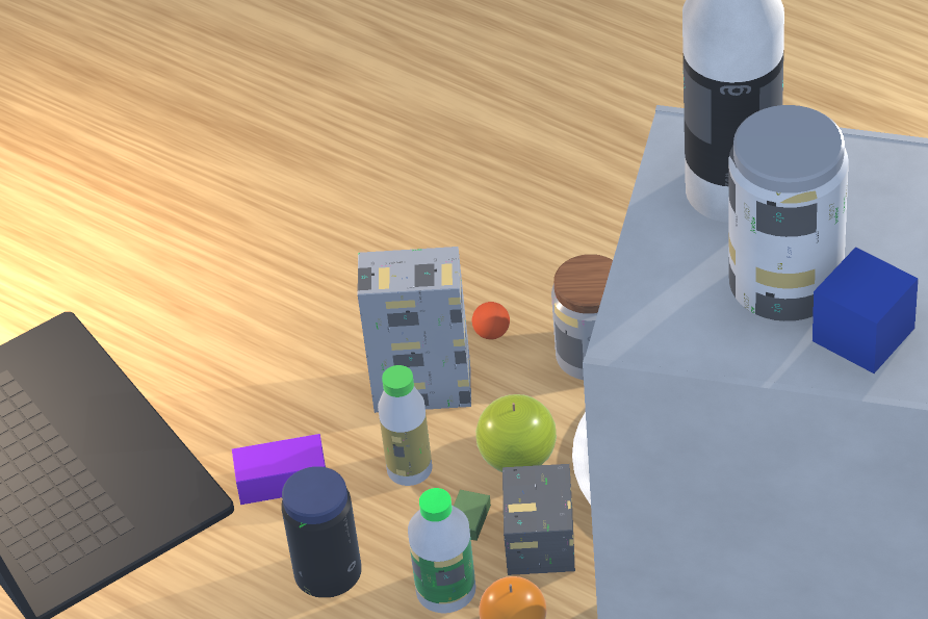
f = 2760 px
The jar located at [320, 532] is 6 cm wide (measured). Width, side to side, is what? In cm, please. 6 cm.
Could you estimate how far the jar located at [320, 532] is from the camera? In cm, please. 242 cm.
